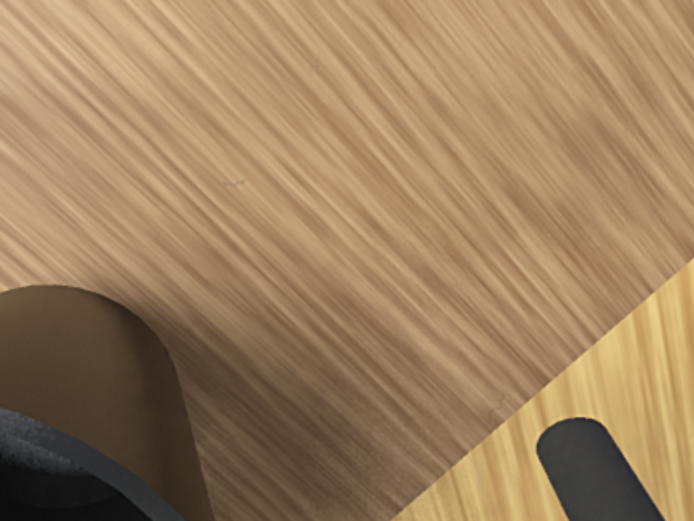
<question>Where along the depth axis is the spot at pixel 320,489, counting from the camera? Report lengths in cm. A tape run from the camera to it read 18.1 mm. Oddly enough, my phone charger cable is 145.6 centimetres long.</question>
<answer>18.1 mm can't be right. It looks like about 18.1 centimetres.</answer>
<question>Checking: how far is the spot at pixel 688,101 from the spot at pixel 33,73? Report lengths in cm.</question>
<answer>15.6 centimetres</answer>
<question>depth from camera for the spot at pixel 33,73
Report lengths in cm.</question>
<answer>14.1 centimetres</answer>
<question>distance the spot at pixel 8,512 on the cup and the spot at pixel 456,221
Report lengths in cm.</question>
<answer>13.6 centimetres</answer>
